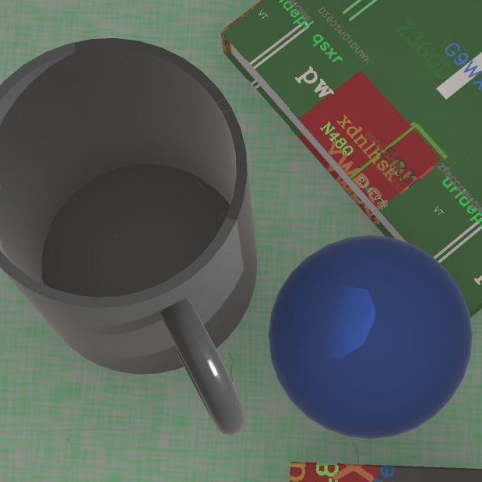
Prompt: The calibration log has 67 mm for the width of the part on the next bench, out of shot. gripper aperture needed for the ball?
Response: 64 mm

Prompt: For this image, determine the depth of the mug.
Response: 465 mm

